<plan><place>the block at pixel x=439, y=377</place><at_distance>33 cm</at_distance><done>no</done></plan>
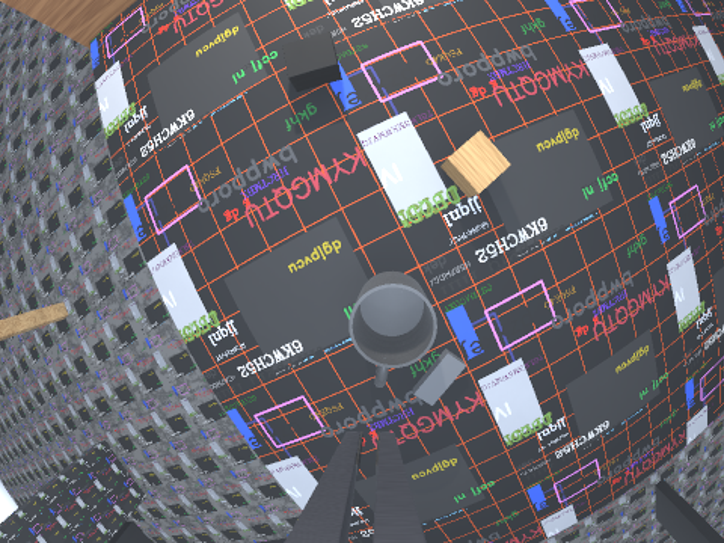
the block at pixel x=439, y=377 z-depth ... 37.1 cm
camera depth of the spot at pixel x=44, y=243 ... 119.2 cm
